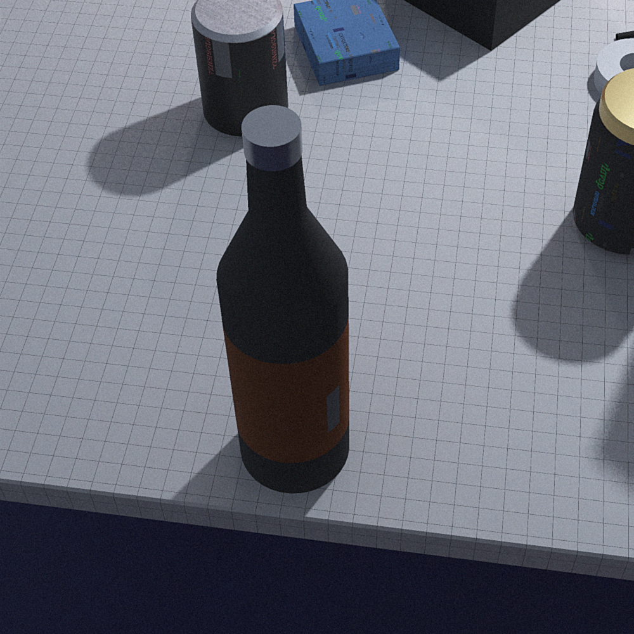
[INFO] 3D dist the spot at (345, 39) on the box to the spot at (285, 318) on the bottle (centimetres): 47
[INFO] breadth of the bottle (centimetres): 7.3
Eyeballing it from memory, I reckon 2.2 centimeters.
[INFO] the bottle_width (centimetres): 7.3
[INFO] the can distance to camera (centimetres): 95.6
